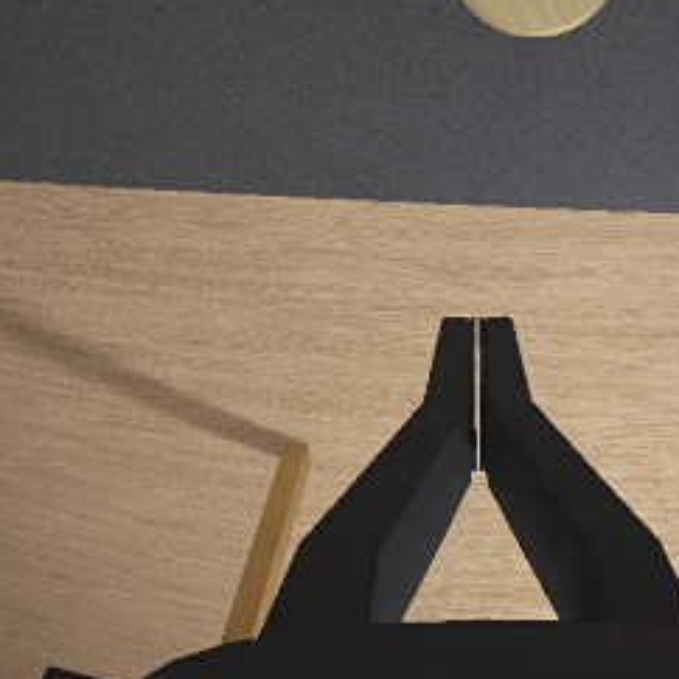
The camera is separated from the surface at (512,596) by 1.9 m.
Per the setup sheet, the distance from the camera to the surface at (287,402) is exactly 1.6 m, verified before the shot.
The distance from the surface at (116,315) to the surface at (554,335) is 0.9 m.
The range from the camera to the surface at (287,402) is 1.6 m.
